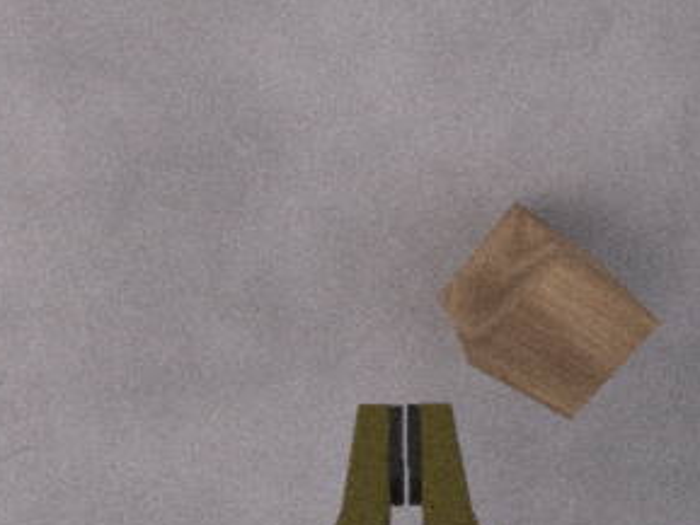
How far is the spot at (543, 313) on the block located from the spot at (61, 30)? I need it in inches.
4.7
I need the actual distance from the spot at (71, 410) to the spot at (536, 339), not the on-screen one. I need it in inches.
4.8
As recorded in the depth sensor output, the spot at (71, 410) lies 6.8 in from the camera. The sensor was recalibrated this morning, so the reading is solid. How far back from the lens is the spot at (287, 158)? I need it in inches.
5.9
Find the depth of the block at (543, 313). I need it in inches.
5.5
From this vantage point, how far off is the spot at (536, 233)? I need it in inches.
5.8
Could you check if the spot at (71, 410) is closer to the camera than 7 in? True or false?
true
